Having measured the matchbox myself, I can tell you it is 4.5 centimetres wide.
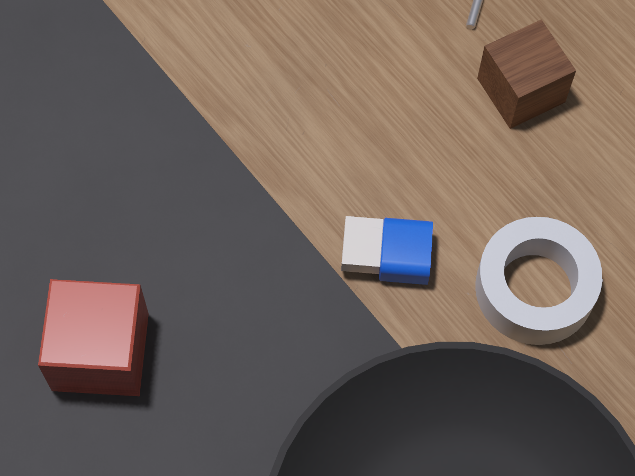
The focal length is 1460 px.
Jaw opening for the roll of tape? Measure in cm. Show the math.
Distance ≈ 62.6 cm
Edges: (481, 258), (595, 303)
Apparent size = √((595 − 481)² + (303 − 258)²) = 123 px
Physical size = distance × apparent size ÷ focal length = 62.6 × 123 ÷ 1460 = 5.3 cm
